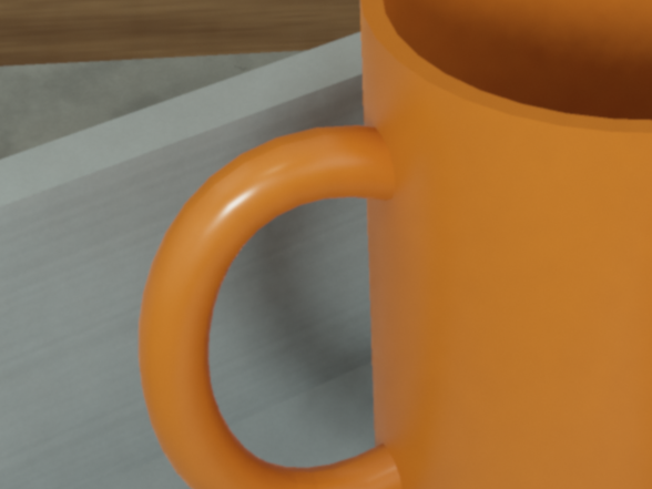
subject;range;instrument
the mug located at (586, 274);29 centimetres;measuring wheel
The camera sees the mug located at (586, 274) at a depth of 29 centimetres.
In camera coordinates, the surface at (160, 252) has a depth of 31 centimetres.
